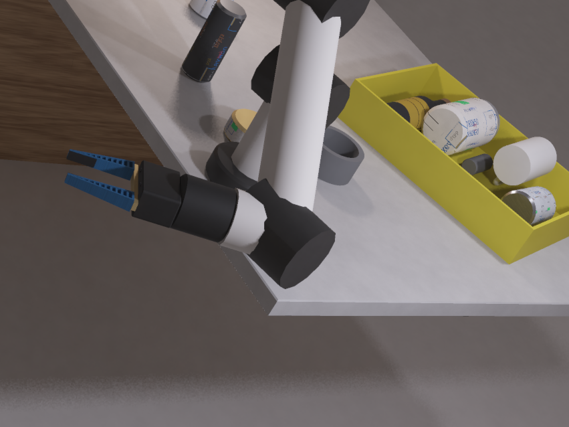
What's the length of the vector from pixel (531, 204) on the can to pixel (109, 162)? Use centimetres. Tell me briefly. The distance from pixel (531, 204) on the can to pixel (109, 162) is 90cm.
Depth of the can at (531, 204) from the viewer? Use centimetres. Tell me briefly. The can at (531, 204) has a depth from the camera of 257cm.
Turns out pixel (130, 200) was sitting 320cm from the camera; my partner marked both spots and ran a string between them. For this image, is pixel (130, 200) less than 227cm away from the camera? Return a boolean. false
